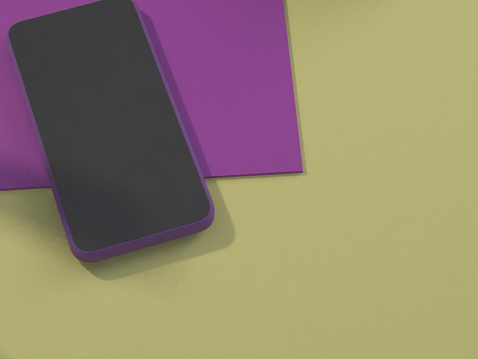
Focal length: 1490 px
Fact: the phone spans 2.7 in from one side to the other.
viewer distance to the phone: 28 in.
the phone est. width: 2.7 in.
